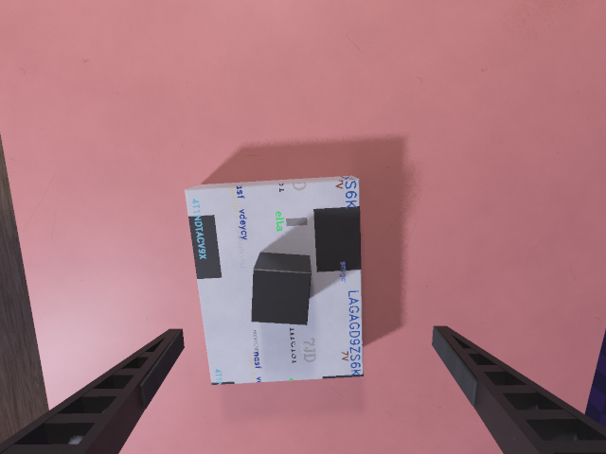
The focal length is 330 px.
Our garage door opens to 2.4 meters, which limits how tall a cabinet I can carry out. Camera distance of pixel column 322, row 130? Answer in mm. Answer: 267 mm.
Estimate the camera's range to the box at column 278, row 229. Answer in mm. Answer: 246 mm.
